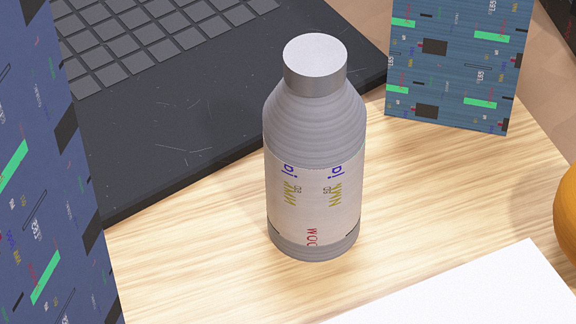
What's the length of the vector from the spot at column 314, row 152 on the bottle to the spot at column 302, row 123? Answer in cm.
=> Approximately 1.5 centimetres
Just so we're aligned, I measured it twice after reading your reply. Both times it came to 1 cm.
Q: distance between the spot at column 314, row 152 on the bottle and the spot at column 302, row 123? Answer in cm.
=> 1 centimetre
